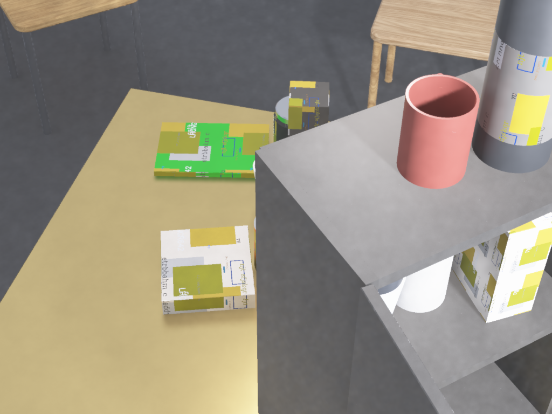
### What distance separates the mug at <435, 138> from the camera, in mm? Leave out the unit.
952

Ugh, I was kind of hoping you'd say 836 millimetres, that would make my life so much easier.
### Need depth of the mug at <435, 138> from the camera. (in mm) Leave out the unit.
952

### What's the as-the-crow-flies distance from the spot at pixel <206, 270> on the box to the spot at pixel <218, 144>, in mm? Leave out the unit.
357

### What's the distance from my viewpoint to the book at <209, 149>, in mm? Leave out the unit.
1827

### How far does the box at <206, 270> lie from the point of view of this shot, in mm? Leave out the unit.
1568

